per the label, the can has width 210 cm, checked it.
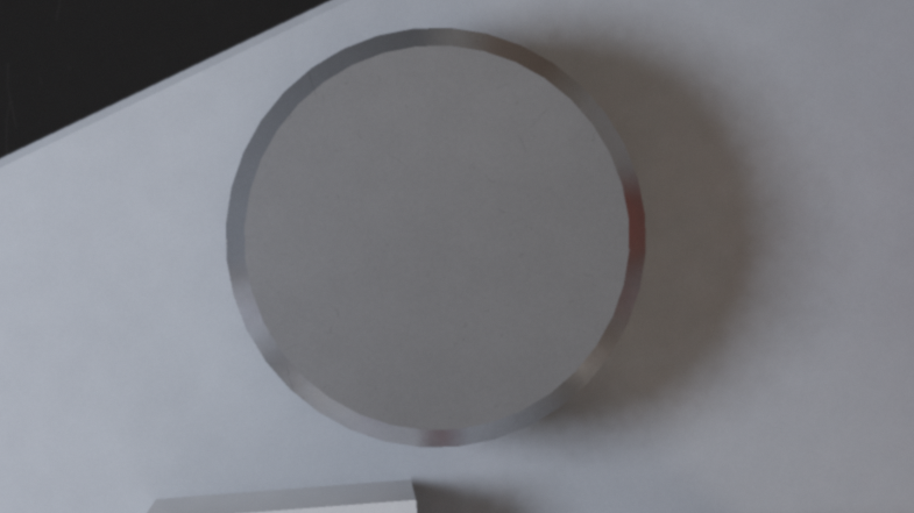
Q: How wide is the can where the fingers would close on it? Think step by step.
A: 210 cm can't be right, so I'll go by the picture.
Distance from the camera ≈ 36.0 cm
Opposite edges: (226, 237), (644, 237)
Size in the image = 644 − 226 = 418 px
Focal length ≈ 1790 px
Real size = distance from the camera × size in the image ÷ focal length = 36.0 × 418 ÷ 1790 = 8.4 cm
